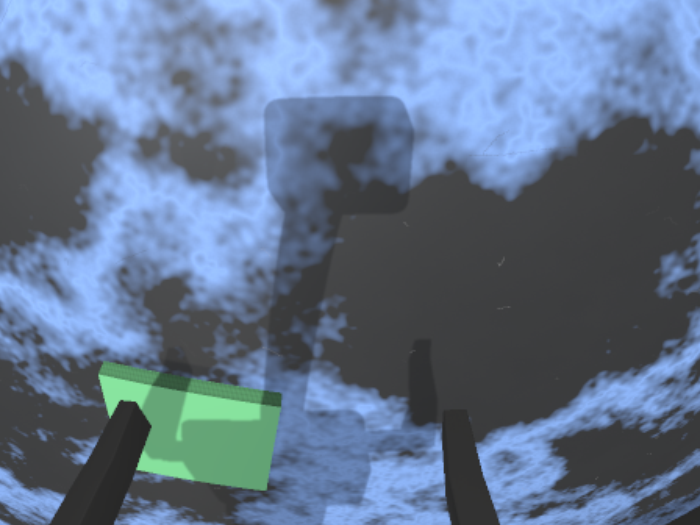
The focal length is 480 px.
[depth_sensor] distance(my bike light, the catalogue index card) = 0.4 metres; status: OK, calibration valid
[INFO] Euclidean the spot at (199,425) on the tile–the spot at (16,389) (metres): 0.096
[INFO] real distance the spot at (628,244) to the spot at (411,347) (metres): 0.084
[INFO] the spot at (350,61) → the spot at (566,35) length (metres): 0.055
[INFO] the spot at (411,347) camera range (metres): 0.165
